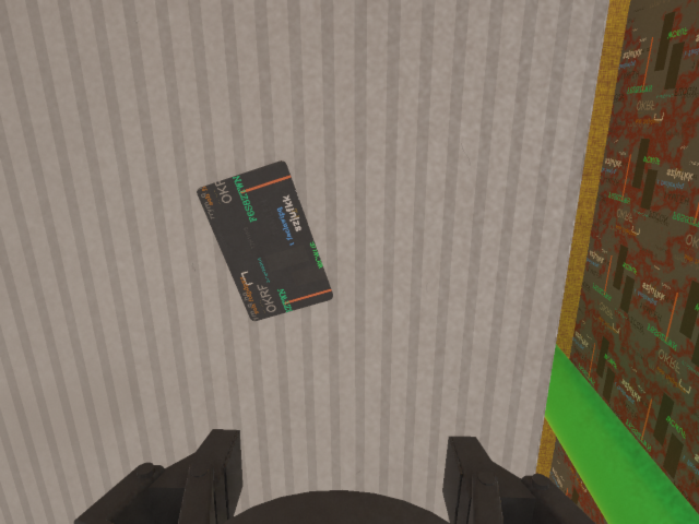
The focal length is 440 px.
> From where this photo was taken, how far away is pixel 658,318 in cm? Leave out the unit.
68.3
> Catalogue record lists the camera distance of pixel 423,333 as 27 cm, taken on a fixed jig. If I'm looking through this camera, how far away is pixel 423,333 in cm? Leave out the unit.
27
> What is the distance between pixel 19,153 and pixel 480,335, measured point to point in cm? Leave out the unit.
28.5
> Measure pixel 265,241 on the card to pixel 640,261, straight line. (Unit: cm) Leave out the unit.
71
